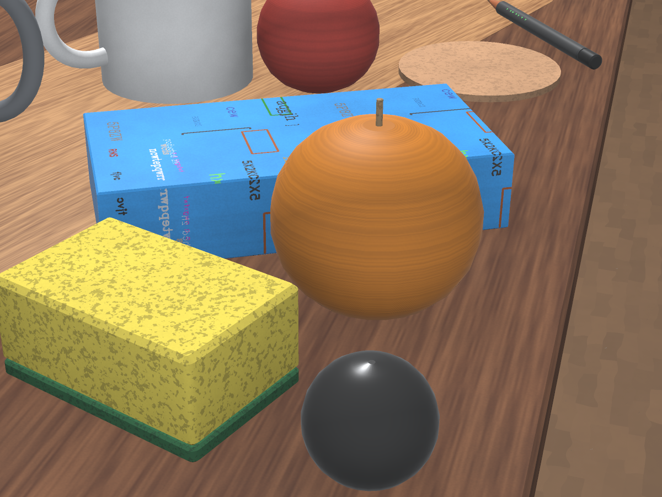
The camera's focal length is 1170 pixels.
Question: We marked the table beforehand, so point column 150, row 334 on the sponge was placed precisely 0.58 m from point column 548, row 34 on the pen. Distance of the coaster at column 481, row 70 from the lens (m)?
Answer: 0.884 m.

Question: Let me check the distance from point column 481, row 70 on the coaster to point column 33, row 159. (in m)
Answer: 0.344 m.

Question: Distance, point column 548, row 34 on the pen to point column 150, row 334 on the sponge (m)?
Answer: 0.58 m.

